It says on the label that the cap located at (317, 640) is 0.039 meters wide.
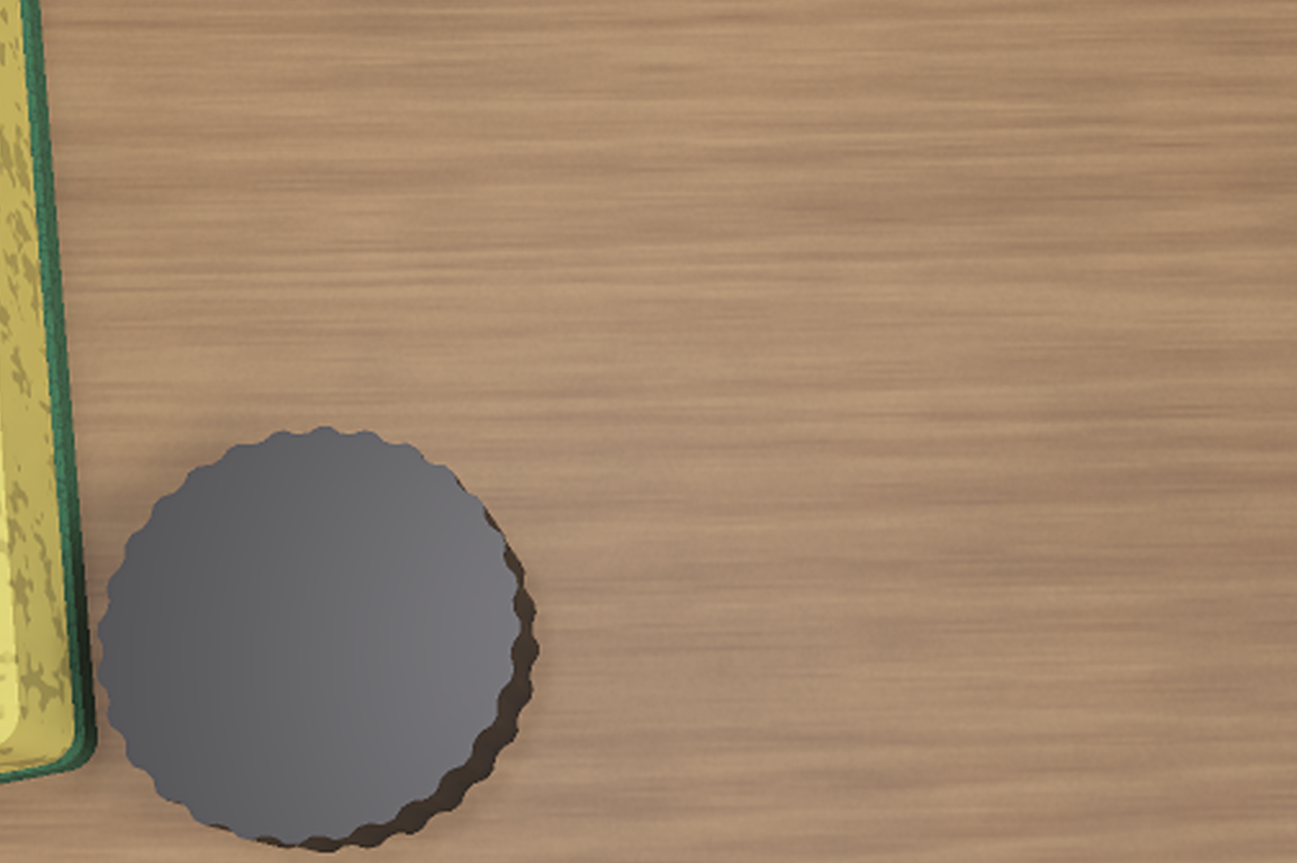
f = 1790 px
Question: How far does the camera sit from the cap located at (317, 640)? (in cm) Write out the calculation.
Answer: Real size = 3.9 cm (given)
Edges: (163, 798), (467, 494)
Size in the image = sqrt((467 - 163)^2 + (798 - 494)^2) = 430 px
Distance = focal length * real size / size in the image = 1790 * 3.9 / 430 = 16.2 cm
